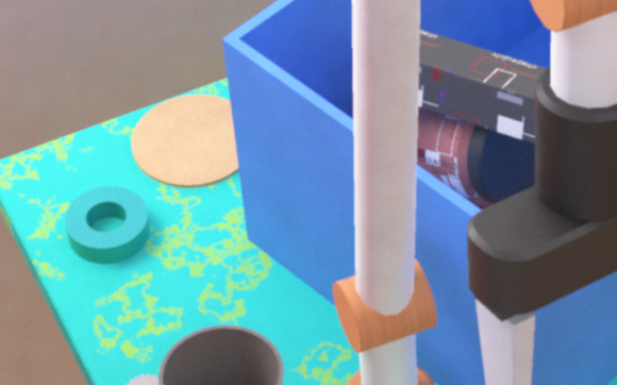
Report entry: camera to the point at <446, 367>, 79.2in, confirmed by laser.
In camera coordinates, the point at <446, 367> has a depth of 79.2in.
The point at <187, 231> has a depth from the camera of 85.6in.
